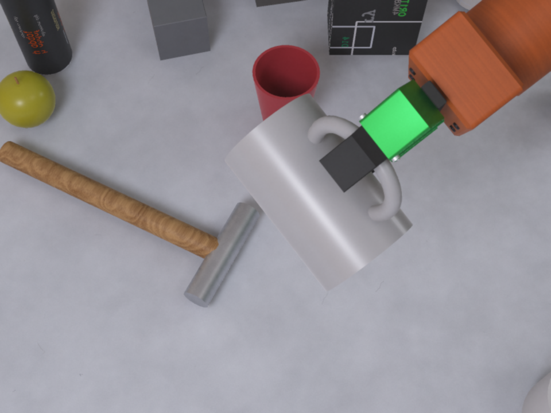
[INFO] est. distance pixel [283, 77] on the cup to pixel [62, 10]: 298 millimeters
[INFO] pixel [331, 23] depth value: 877 millimeters
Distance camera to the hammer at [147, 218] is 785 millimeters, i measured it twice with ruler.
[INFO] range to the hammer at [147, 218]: 785 millimeters
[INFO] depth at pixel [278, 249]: 798 millimeters
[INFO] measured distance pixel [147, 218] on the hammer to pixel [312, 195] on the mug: 366 millimeters
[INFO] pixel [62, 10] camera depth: 940 millimeters
